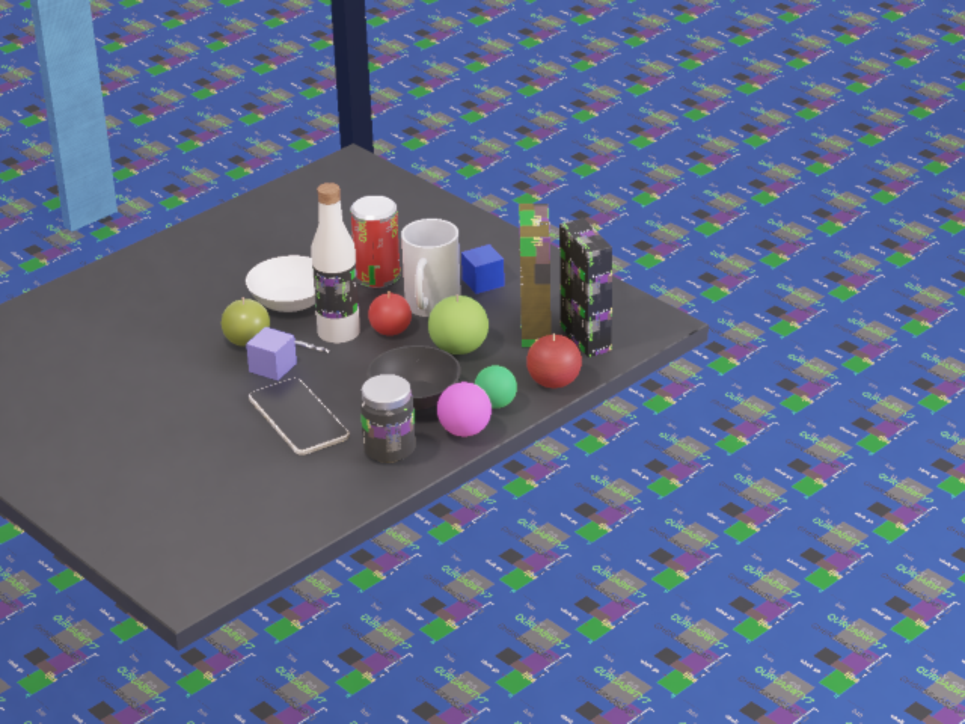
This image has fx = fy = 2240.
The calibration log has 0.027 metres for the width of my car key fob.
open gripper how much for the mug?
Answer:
0.08 metres.
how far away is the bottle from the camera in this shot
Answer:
3.08 metres.
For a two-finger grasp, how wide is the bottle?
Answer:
0.06 metres.
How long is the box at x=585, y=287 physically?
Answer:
0.18 metres.
